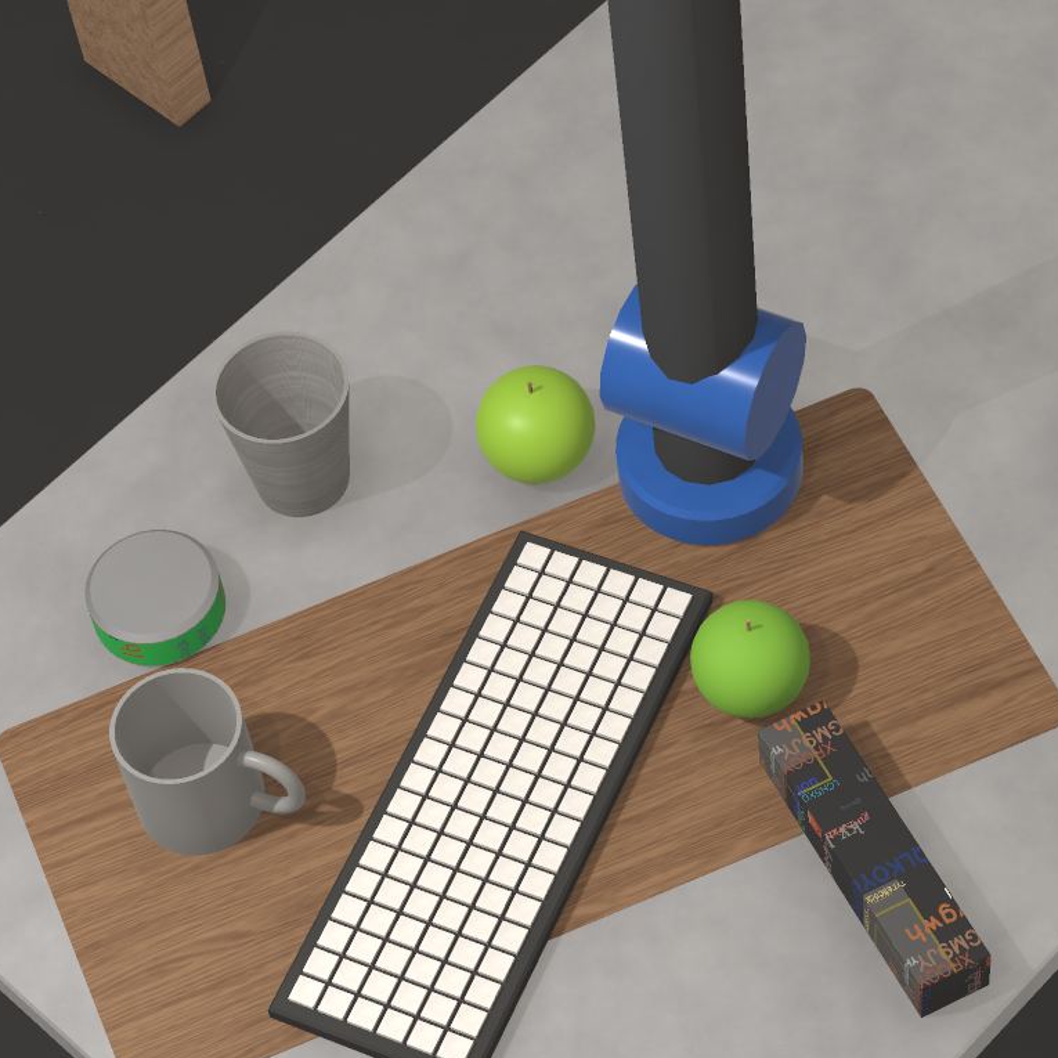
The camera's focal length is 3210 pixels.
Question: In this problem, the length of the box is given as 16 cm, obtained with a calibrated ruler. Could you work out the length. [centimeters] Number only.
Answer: 16

